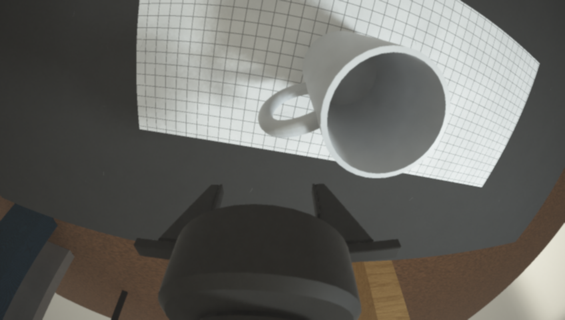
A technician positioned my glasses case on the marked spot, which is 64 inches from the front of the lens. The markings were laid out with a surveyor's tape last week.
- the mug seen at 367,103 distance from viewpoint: 8 inches
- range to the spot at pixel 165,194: 11 inches
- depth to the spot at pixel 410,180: 11 inches
